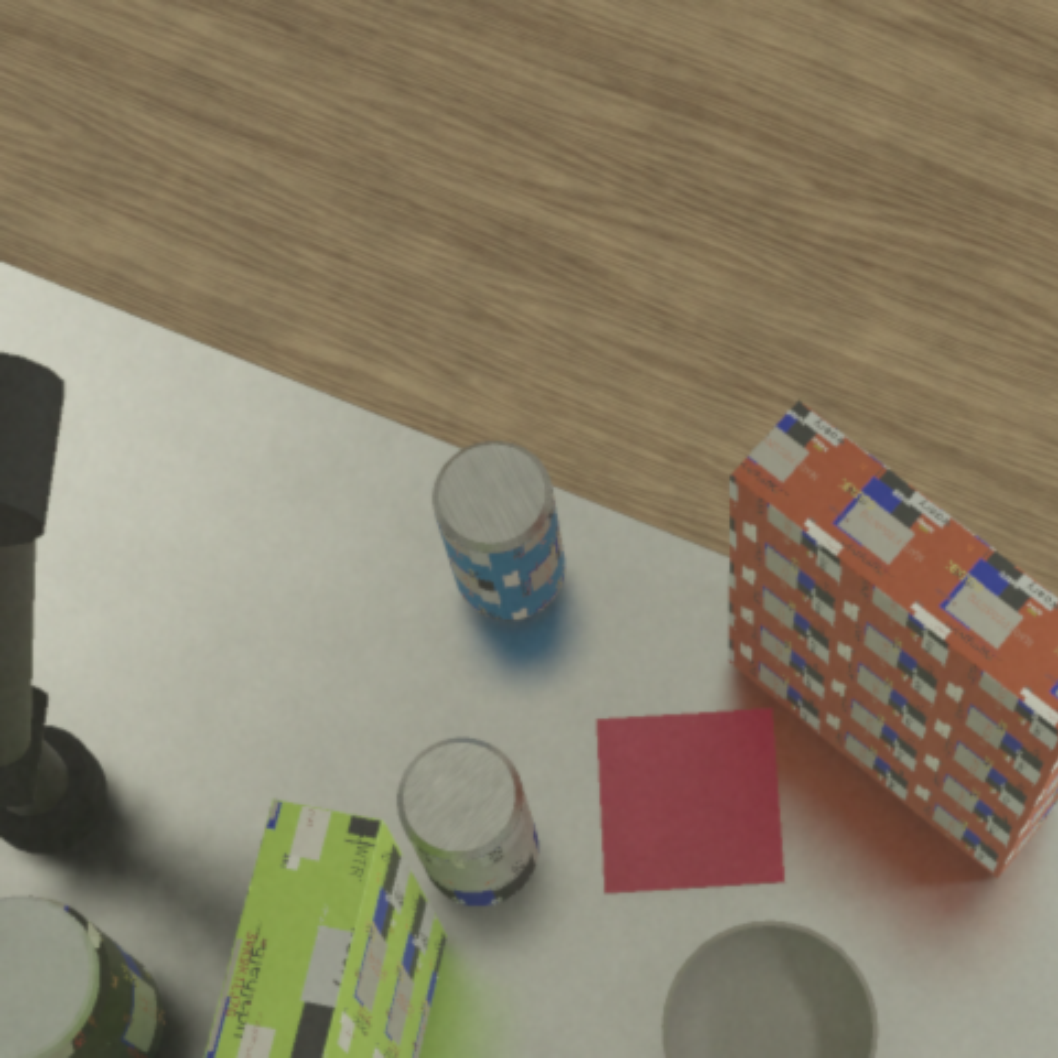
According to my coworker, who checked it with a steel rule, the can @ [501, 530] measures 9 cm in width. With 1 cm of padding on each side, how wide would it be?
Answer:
11 cm.
